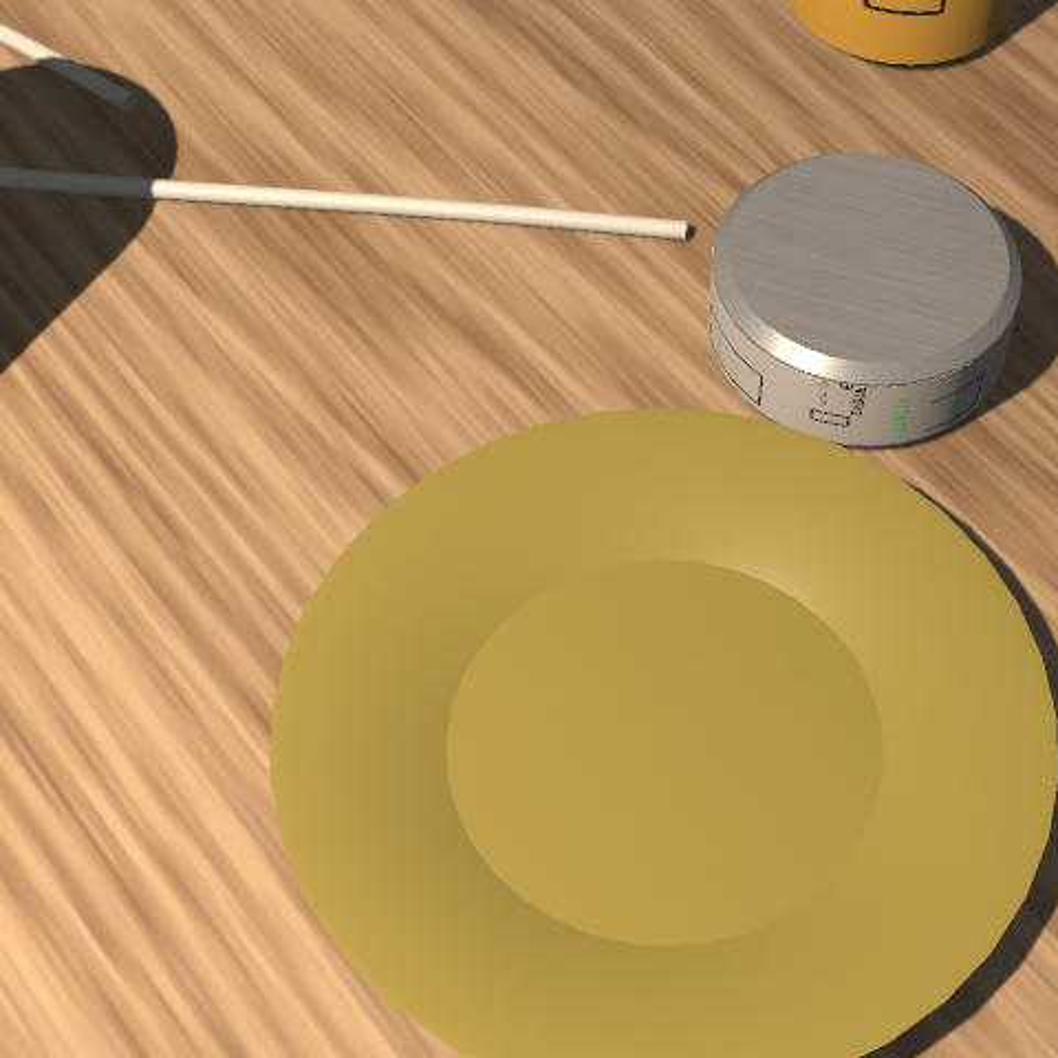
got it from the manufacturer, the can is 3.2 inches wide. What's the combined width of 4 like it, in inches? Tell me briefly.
Going by the figure you gave, it's 12.8 inches.
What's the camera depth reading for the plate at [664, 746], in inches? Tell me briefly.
The depth is 19.2 inches.
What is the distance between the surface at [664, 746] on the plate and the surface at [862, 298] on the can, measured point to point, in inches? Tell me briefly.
5.2 inches
